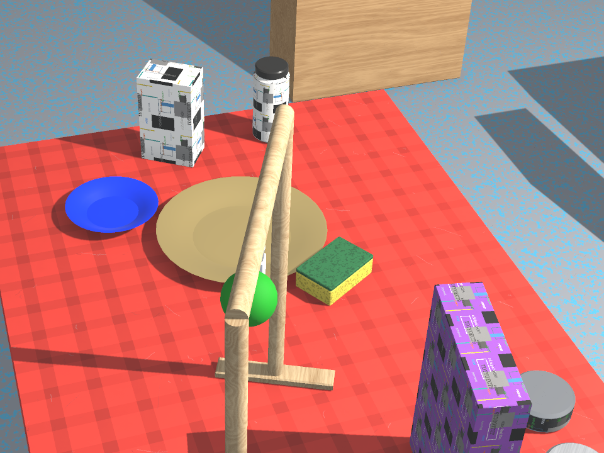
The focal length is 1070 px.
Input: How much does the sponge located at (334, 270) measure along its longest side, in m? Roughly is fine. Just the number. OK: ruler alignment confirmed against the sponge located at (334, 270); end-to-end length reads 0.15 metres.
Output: 0.15
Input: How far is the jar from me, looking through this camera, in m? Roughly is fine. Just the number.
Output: 2.47
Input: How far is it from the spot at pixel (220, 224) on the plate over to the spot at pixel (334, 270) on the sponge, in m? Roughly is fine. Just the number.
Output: 0.31
